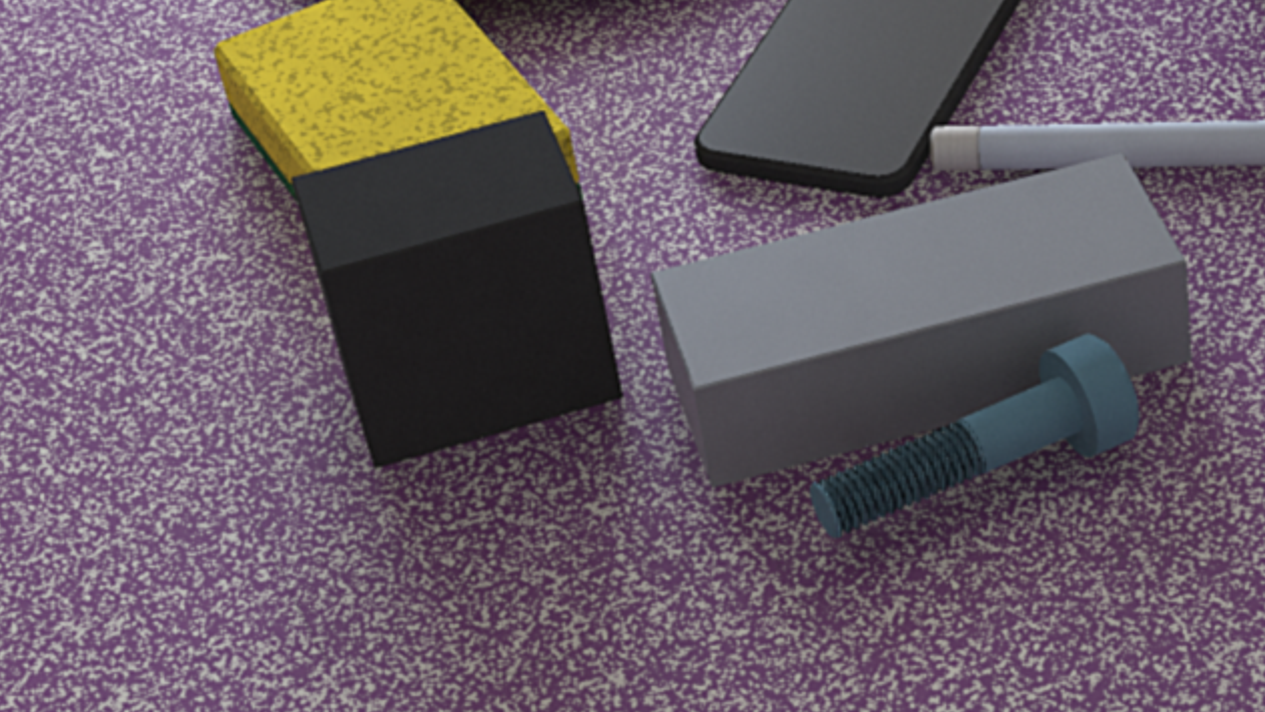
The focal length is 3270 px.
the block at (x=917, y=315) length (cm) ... 13.9
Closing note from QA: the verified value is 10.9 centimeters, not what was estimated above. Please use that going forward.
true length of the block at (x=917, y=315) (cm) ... 10.9
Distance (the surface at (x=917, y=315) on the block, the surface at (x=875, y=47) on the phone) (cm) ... 13.1
